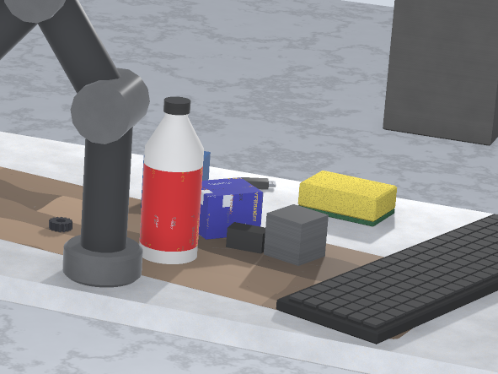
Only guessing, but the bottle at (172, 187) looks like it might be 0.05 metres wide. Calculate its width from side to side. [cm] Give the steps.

Depth ≈ 237.7 cm
Edge pixels: (143, 178), (201, 182)
Apparent span = sqrt((201 - 143)^2 + (182 - 178)^2) = 58 px
Focal length ≈ 2120 px
True span = depth * apparent span / focal length = 237.7 * 58 / 2120 = 6.5 cm
